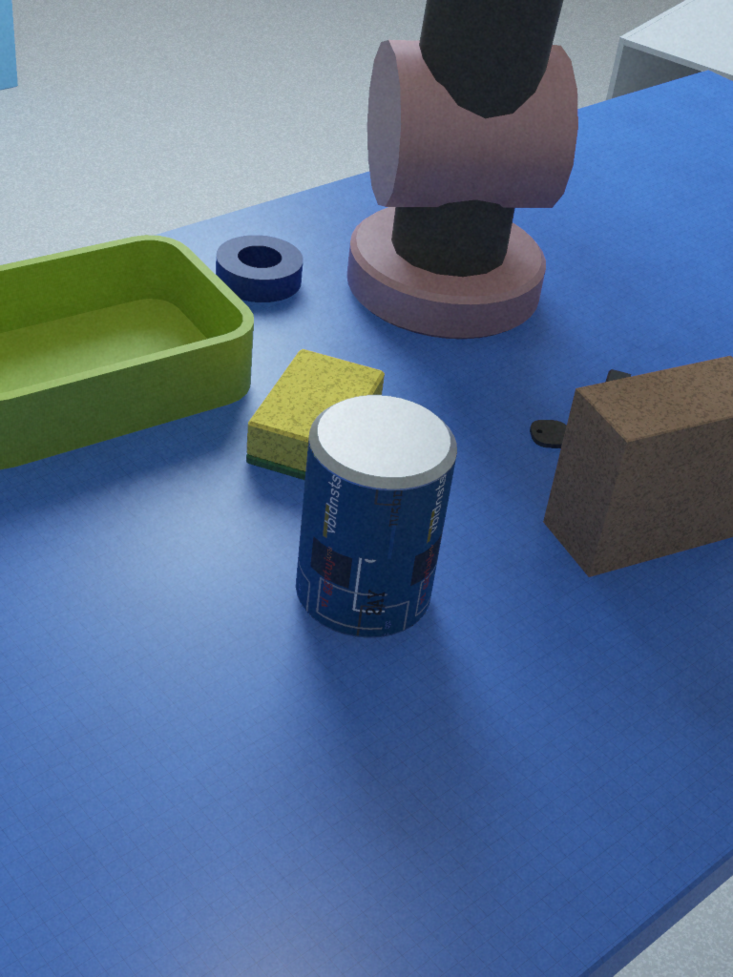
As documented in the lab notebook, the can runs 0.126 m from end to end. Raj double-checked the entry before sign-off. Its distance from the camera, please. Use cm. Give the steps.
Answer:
Physical size ≈ 12.6 cm (as stated)
Endpoints: (365, 636), (387, 396)
Apparent size = √((387 − 365)² + (636 − 396)²) = 241 px
Focal length ≈ 1330 px
Depth = focal length × physical size / apparent size = 1330 × 12.6 / 241 = 69.5 cm
